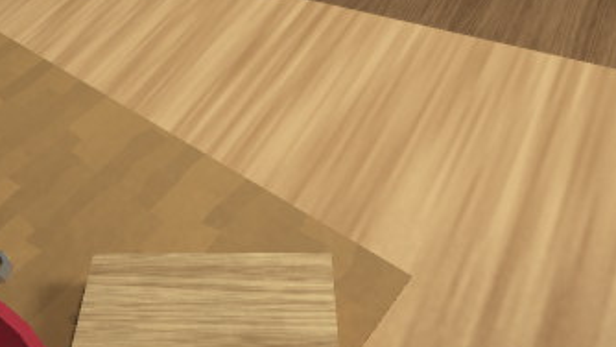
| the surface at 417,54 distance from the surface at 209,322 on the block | 14.5 cm |
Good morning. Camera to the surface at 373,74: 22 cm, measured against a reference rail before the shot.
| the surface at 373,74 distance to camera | 22 cm |
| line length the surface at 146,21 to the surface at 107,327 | 15.6 cm |
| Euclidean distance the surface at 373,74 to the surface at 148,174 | 9.2 cm |
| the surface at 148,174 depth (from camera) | 19 cm |
